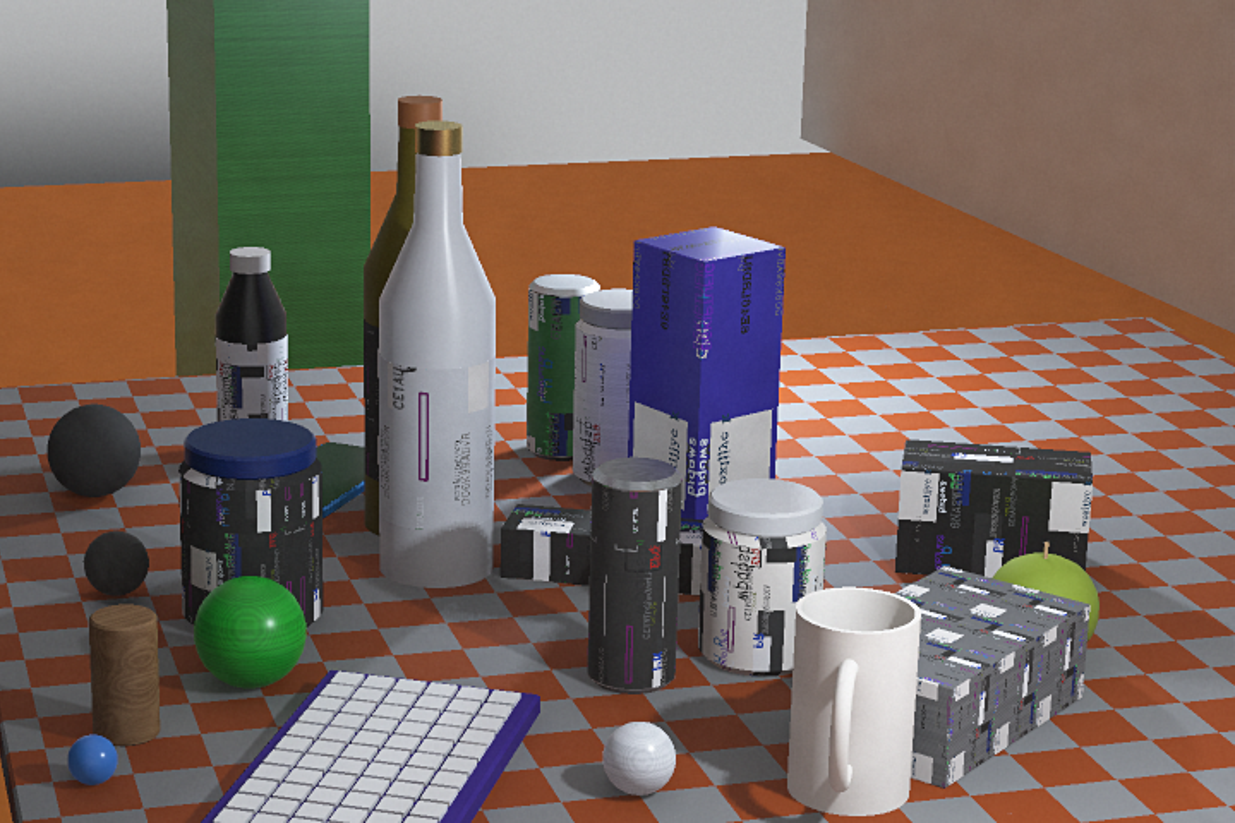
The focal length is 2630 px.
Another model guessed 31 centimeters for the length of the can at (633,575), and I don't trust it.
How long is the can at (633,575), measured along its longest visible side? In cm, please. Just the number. 14
